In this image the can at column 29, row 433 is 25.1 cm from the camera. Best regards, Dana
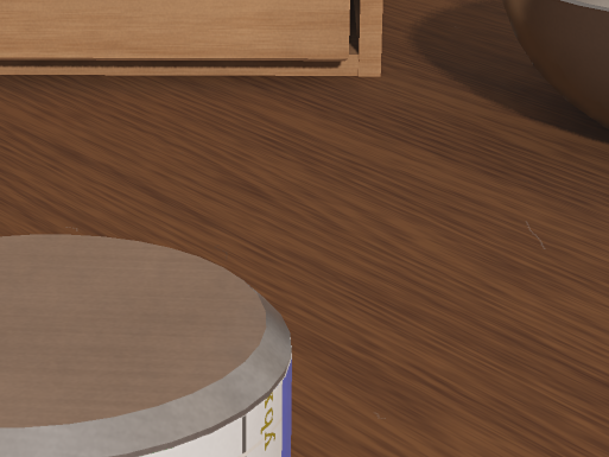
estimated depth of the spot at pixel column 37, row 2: 52.9 cm.
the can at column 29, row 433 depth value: 25.1 cm.
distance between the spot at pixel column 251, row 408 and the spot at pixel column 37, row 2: 28.5 cm.
